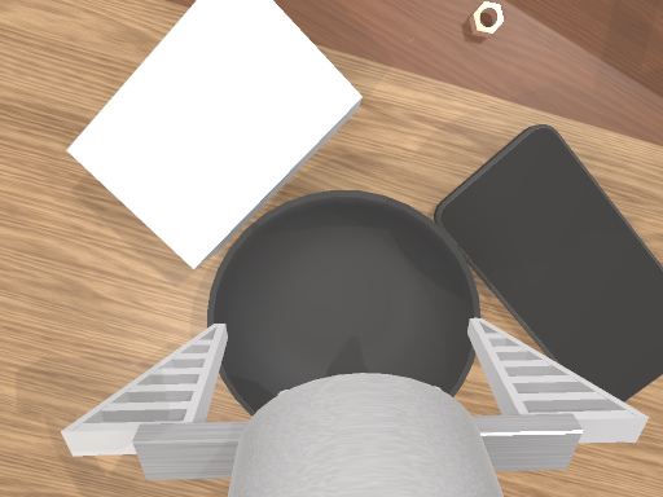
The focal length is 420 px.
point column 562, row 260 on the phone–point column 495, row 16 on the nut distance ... 13 centimetres
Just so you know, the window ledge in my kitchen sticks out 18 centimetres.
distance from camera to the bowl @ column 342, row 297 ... 23 centimetres
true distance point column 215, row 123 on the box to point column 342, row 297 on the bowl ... 11 centimetres
